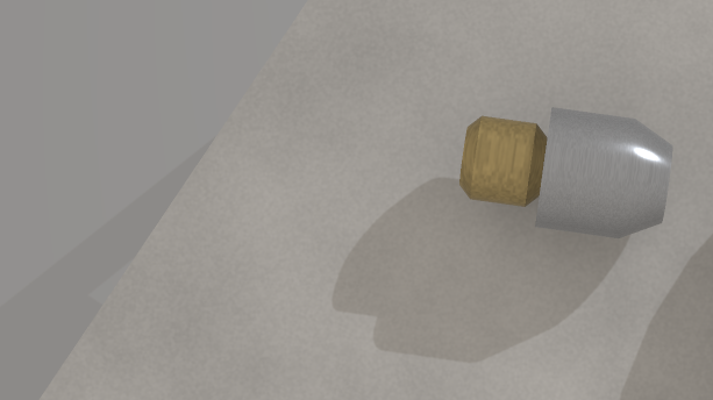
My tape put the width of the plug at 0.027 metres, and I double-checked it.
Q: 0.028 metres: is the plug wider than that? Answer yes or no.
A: No
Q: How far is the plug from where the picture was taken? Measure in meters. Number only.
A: 0.624
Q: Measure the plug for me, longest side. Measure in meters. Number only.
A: 0.046
